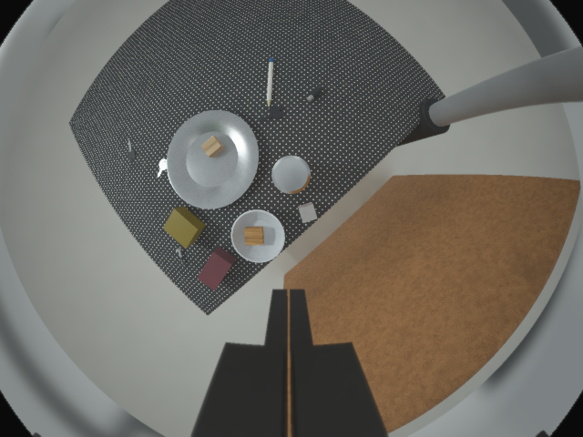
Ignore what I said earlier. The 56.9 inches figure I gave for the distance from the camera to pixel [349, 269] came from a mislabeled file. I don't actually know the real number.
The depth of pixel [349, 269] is 28.1 inches.
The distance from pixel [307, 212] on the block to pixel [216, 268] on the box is 8.4 inches.
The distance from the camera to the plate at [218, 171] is 15.8 inches.
